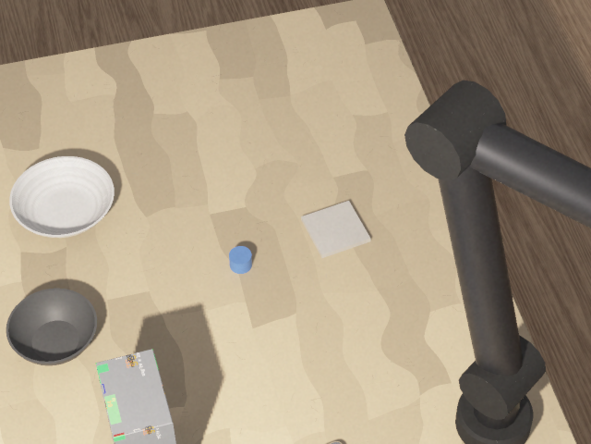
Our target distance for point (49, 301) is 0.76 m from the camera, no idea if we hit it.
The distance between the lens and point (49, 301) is 1.77 m.
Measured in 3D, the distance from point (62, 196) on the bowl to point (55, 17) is 1.28 m.
